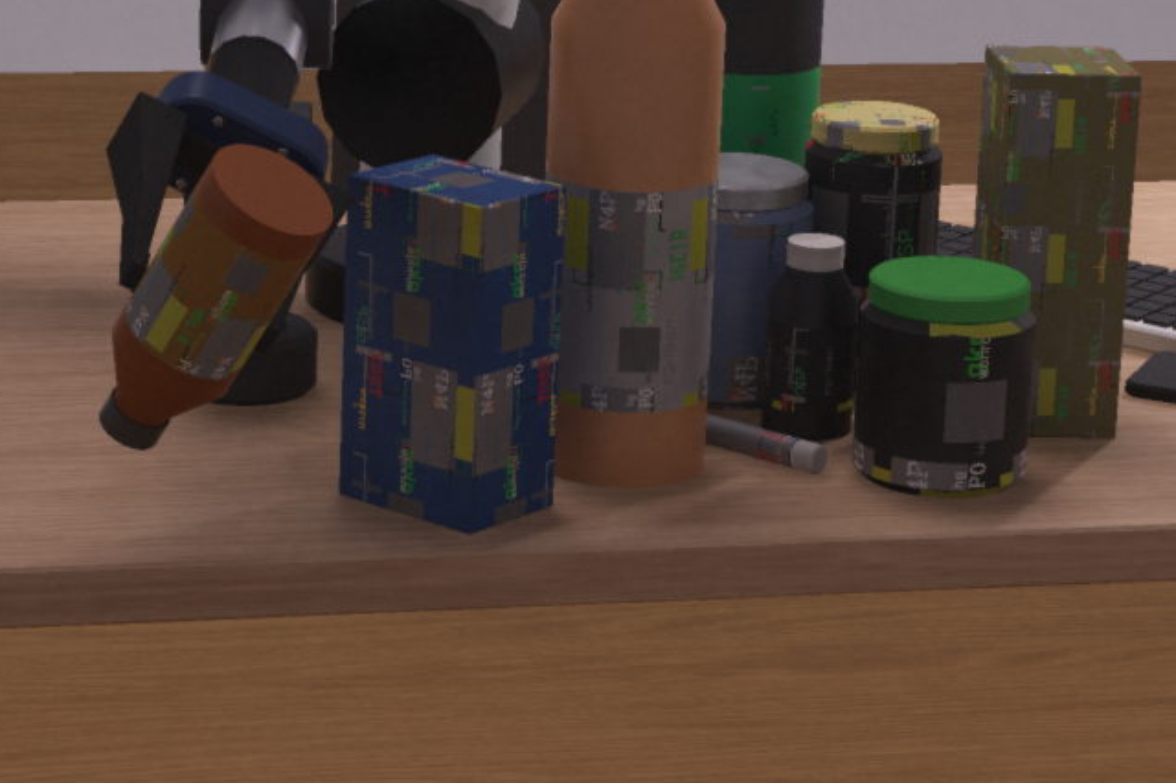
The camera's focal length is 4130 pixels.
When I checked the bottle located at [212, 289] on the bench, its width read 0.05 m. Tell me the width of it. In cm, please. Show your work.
Physical span = 5.0 cm (your figure)
So the width is 5.0 cm.
